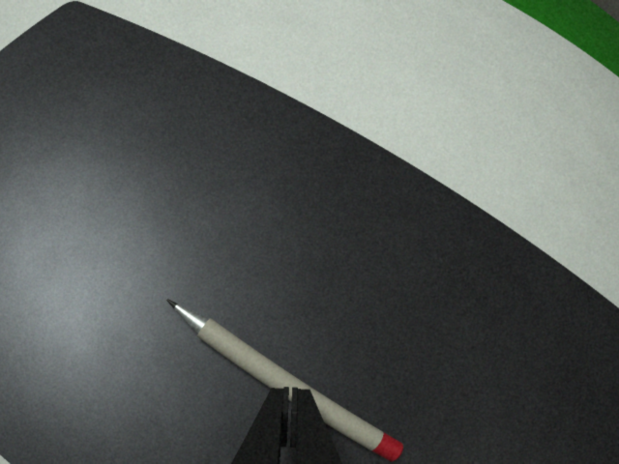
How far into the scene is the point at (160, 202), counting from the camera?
17.9 cm.

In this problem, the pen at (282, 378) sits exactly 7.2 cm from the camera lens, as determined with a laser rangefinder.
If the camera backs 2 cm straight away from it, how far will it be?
9.2 cm.

